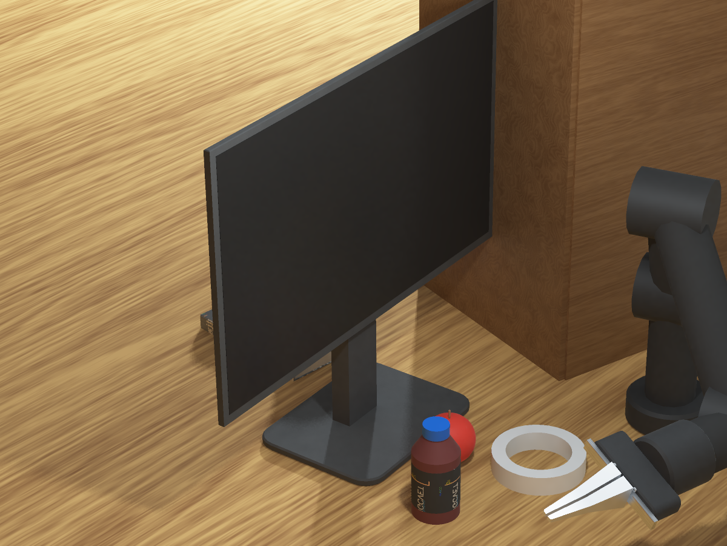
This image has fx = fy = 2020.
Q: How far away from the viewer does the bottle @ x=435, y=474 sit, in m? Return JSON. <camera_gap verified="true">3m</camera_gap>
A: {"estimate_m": 3}
